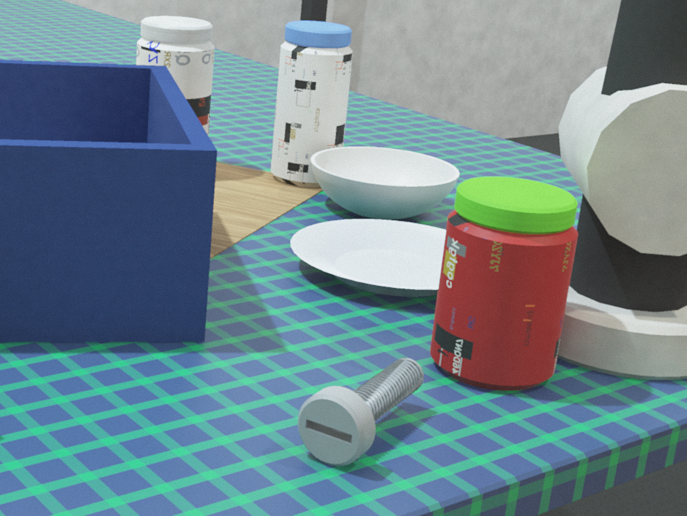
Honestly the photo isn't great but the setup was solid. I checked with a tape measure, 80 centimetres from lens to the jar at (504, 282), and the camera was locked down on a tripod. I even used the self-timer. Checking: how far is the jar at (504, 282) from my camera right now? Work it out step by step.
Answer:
Depth: about 80.0 cm (your figure)
There's nothing to calculate: the depth is 80.0 cm.
